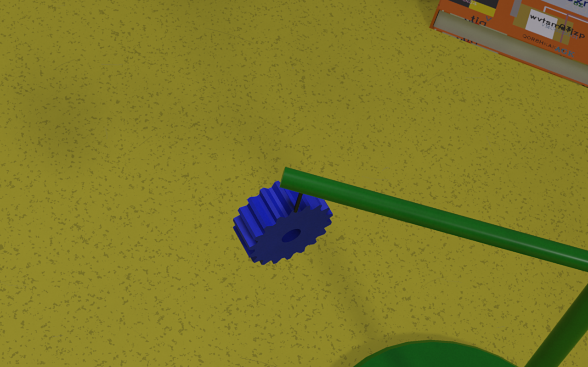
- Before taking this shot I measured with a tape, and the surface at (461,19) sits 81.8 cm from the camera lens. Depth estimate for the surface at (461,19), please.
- 81.8 cm
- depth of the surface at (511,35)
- about 81.1 cm
